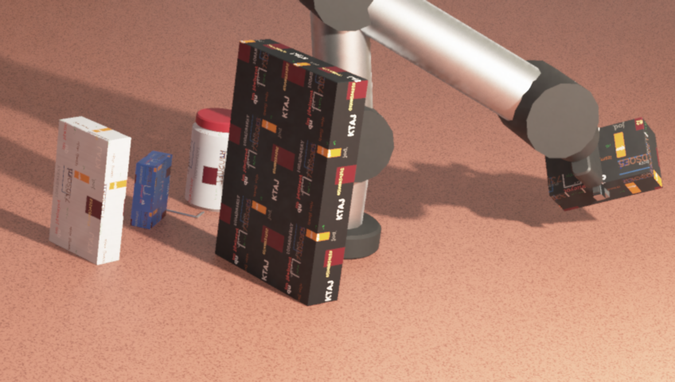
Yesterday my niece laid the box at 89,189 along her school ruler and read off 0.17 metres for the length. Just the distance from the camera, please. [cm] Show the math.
True size = 17.0 cm, as given
Edge pixels: (83, 257), (95, 123)
Apparent size = sqrt((95 - 83)^2 + (257 - 123)^2) = 135 px
Focal length: about 1830 px
Depth = focal length * true size / apparent size = 1830 * 17.0 / 135 = 230.4 cm
